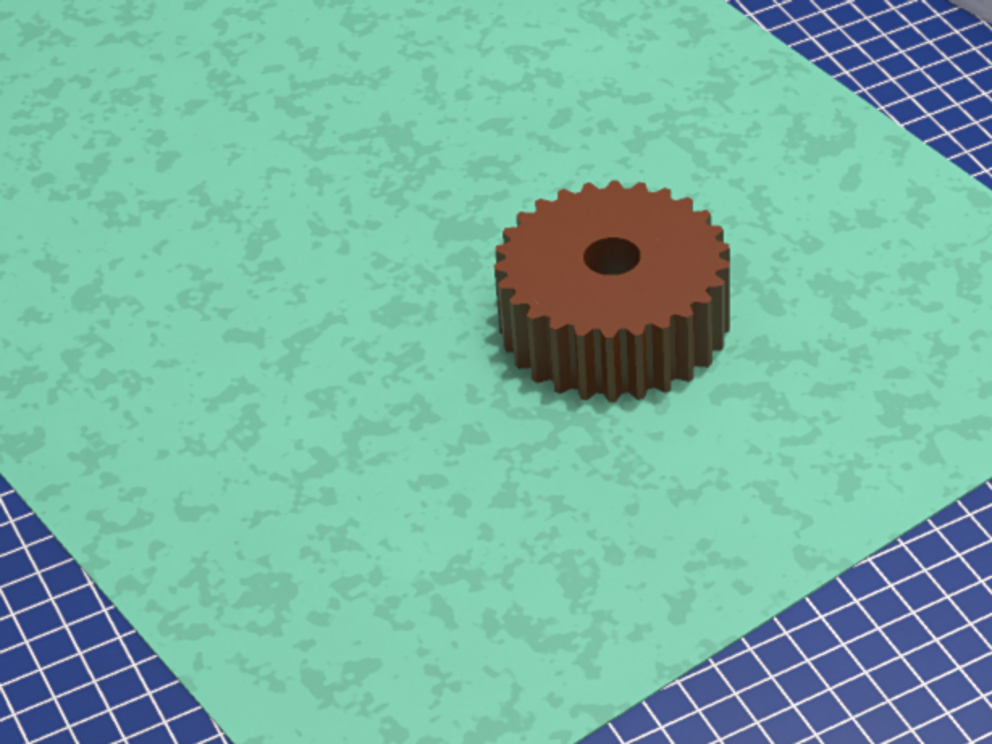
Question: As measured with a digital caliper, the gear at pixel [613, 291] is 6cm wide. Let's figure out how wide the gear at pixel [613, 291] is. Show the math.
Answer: Physical size = 6.0 cm (given)
No estimate is needed, so the answer is 6.0 cm.
